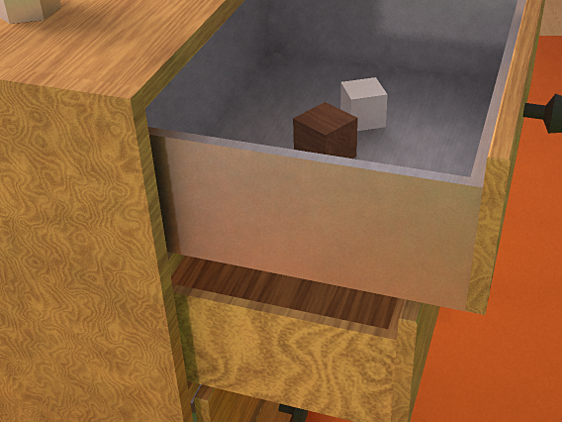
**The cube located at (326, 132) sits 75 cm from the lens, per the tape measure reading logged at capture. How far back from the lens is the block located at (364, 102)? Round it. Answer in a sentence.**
Relative to the camera, the block located at (364, 102) sits at a depth of 81 cm.

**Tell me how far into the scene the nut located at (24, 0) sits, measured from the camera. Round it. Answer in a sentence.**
The camera is separated from the nut located at (24, 0) by 67 cm.

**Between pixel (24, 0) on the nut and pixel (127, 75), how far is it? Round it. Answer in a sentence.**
A string stretched from pixel (24, 0) on the nut to pixel (127, 75) would measure 14 cm.

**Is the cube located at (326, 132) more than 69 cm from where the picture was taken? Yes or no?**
yes

